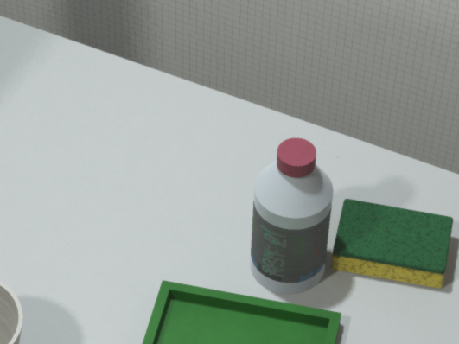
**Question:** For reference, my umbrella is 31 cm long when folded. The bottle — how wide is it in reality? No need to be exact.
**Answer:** 6 cm

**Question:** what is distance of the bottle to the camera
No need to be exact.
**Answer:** 116 cm

